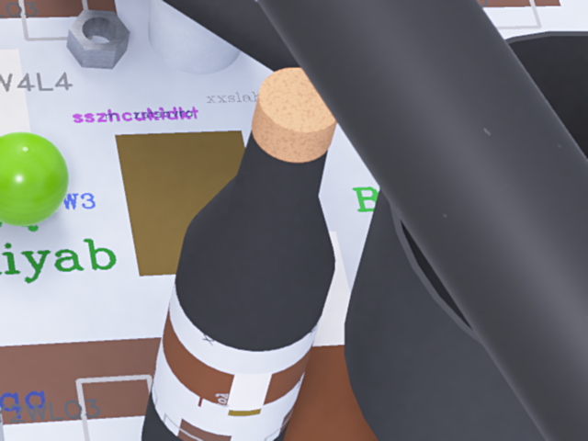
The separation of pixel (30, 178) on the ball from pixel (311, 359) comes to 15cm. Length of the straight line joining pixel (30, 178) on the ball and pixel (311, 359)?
15cm.
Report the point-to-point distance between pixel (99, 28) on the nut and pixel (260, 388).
28cm.
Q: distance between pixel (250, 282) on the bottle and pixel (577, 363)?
36cm.
